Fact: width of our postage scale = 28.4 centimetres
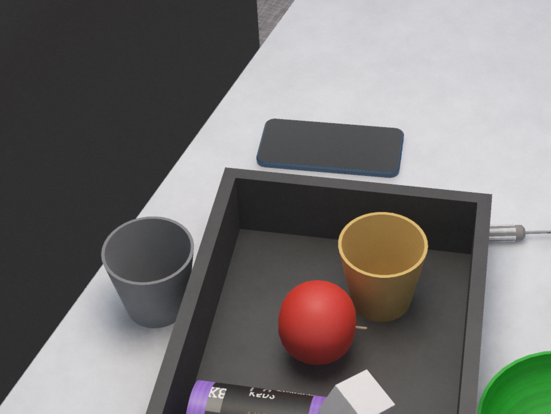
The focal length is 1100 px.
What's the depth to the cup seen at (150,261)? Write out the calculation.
Actual size ≈ 8.3 cm
Edge pixels: (101, 254), (187, 282)
Size in the image = sqrt((187 - 101)^2 + (282 - 254)^2) = 90 px
Depth = focal length * actual size / size in the image = 1100 * 8.3 / 90 = 101.4 cm
